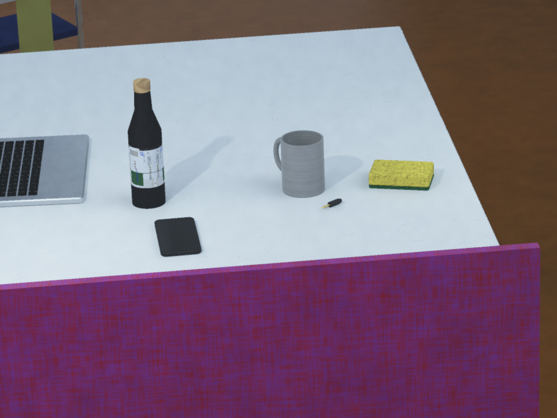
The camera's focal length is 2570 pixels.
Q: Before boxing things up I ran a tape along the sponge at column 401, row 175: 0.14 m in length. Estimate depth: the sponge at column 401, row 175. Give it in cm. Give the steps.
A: Real span = 14.0 cm (from the question)
Edges: (369, 173), (433, 176)
Apparent span = sqrt((433 - 369)^2 + (176 - 173)^2) = 64 px
Depth = focal length * real span / apparent span = 2570 * 14.0 / 64 = 562.2 cm
